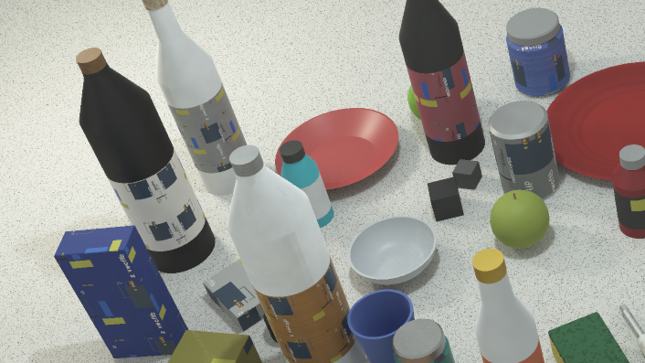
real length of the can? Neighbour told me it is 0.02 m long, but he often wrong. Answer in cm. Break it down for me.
Depth ≈ 150.7 cm
Edges: (514, 101), (532, 191)
Apparent span = √((532 - 514)² + (191 - 101)²) = 92 px
Focal length ≈ 1220 px
Actual span = depth × apparent span / focal length = 150.7 × 92 / 1220 = 11.4 cm
